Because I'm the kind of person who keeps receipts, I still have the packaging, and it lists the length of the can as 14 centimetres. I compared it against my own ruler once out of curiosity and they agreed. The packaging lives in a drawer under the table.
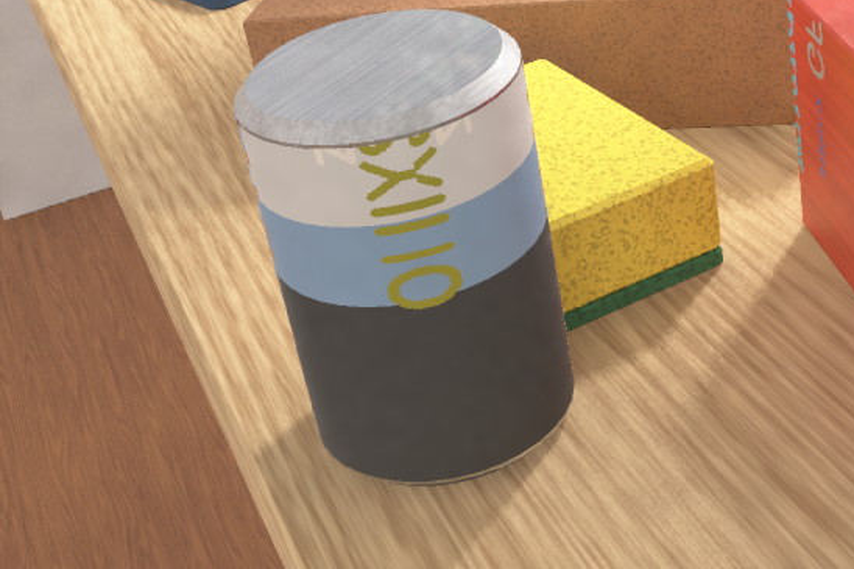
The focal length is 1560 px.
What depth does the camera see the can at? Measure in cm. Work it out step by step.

Real span ≈ 14.0 cm (given)
Edges: (366, 16), (444, 484)
Span in pixels = √((444 - 366)² + (484 - 16)²) = 474 px
Distance from the camera = focal length · real span / span in pixels = 1560 · 14.0 / 474 = 46.1 cm
